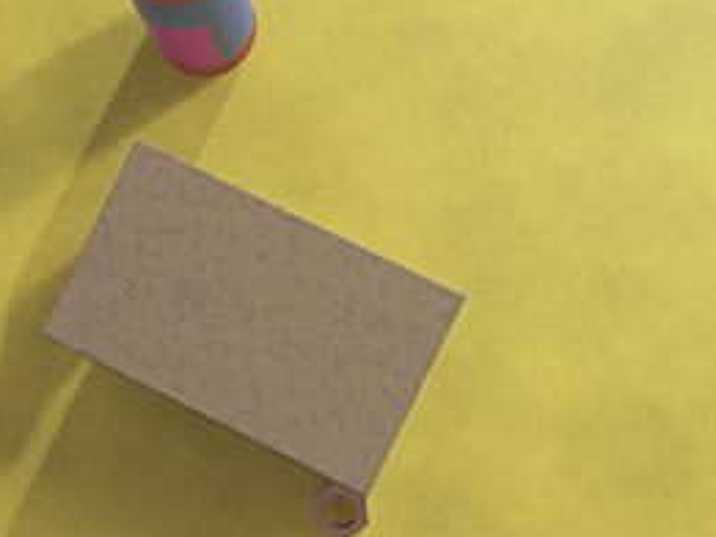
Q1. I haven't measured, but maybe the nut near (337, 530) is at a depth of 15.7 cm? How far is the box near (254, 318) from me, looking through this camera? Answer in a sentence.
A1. I'd estimate 35.6 cm.

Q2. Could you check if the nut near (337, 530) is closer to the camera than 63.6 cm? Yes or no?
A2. Yes

